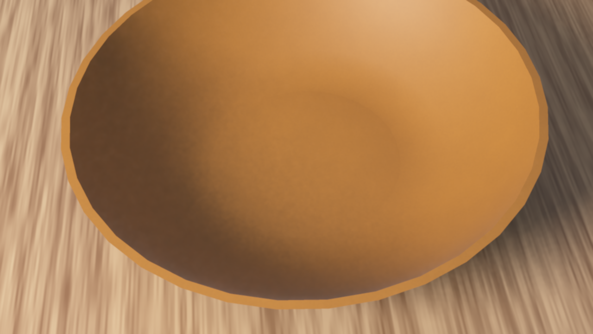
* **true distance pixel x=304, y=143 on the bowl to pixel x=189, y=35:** 2.6 inches
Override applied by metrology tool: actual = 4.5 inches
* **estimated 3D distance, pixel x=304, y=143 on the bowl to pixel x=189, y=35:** 4.5 inches
